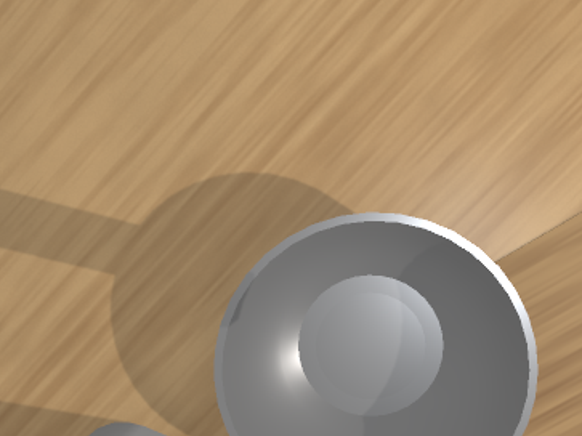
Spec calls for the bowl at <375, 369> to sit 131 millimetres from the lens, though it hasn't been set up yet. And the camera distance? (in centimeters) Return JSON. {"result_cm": 21.2}
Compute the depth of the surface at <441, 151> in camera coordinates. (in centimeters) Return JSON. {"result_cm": 20.9}
